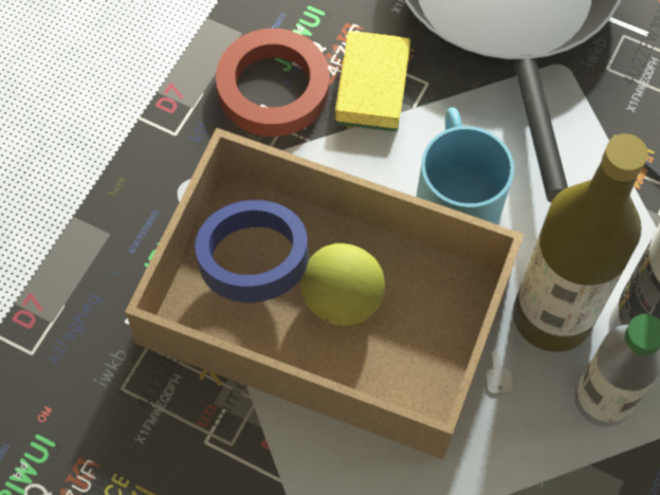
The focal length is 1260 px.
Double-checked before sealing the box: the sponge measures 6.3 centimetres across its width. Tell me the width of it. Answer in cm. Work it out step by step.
Actual span = 6.3 cm (from the question)
There's nothing to calculate: the width is 6.3 cm.
